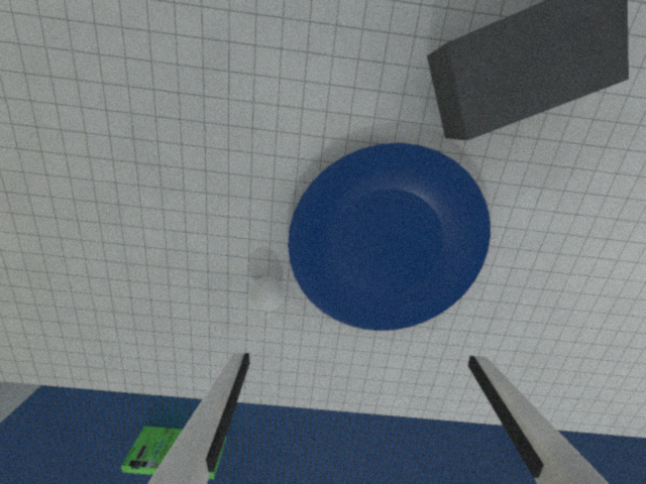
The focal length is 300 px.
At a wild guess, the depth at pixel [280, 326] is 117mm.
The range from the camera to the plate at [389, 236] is 347mm.
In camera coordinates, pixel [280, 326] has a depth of 397mm.
